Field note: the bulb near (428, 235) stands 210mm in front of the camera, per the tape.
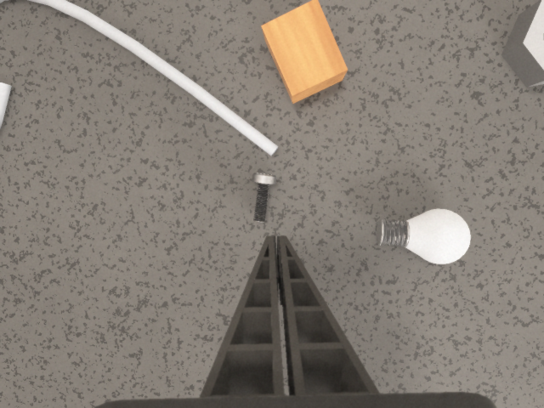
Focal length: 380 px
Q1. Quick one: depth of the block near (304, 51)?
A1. That's 208mm.

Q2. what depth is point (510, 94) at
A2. The depth is 227mm.

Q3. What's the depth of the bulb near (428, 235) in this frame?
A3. It's 210mm, as stated.

